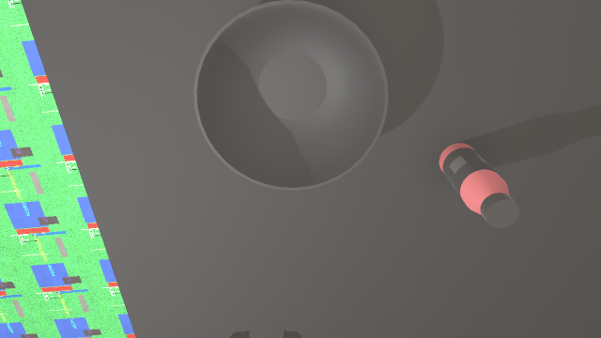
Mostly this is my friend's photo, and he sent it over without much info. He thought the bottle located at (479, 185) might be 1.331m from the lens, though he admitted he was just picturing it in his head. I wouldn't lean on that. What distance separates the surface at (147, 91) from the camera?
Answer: 0.471m
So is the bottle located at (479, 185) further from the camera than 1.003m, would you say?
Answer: No
